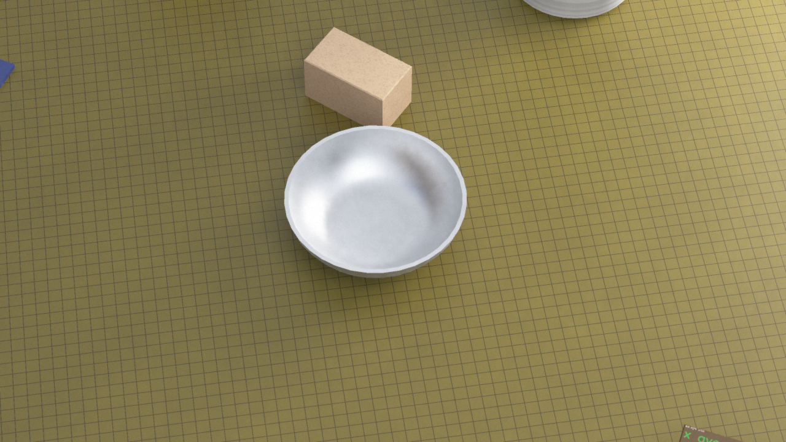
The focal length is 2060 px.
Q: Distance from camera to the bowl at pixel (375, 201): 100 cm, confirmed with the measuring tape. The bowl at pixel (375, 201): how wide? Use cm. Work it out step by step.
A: Distance ≈ 100.0 cm (from the question)
Edges: (284, 201), (466, 201)
Apparent size = 466 - 284 = 182 px
Actual size = distance * apparent size / focal length = 100.0 * 182 / 2060 = 8.8 cm
